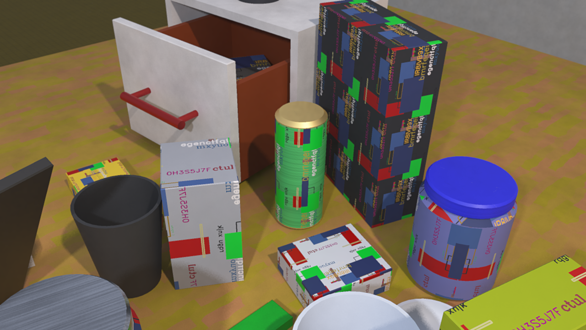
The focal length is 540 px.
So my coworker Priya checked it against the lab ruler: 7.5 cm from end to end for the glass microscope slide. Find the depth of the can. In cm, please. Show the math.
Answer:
Actual size ≈ 13.9 cm
Edges: (301, 101), (301, 228)
Size in the image = 228 - 101 = 127 px
Depth = focal length · actual size / size in the image = 540 · 13.9 / 127 = 59.1 cm
